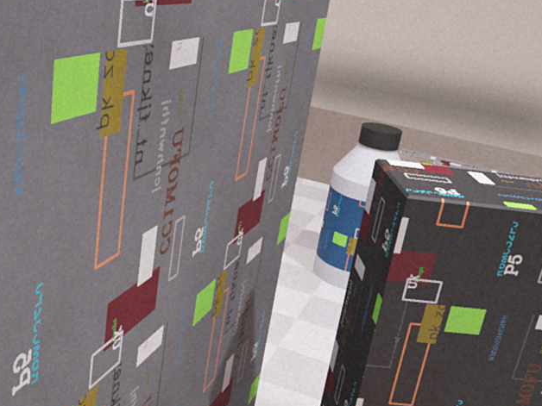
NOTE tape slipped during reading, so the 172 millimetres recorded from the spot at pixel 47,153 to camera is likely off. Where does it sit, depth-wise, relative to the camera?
~127 millimetres
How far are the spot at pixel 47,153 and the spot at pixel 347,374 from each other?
~151 millimetres
